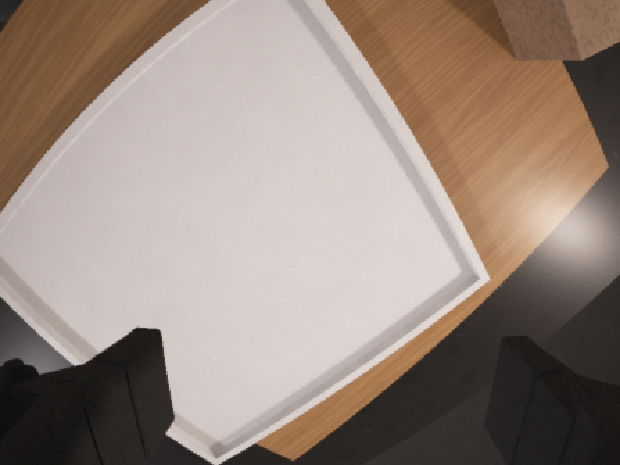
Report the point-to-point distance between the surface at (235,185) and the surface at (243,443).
22.6cm
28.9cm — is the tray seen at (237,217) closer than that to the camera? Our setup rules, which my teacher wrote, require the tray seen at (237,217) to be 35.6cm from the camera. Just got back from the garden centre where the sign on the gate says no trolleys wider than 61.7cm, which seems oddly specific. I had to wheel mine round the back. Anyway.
yes
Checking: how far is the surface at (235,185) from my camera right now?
24.1cm
